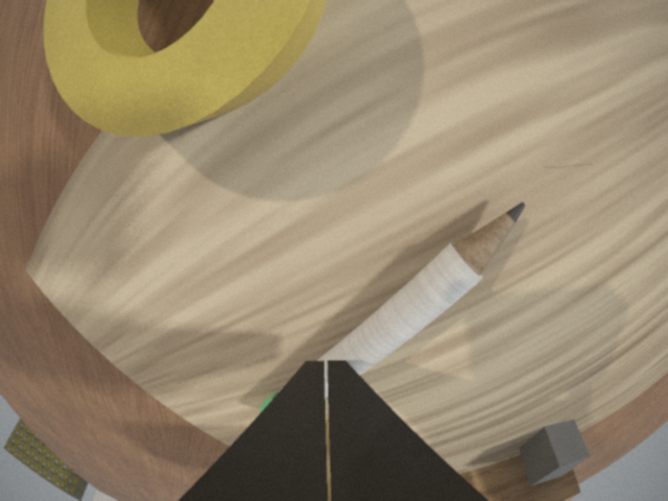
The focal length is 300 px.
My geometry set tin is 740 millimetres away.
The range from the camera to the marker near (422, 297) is 74 millimetres.
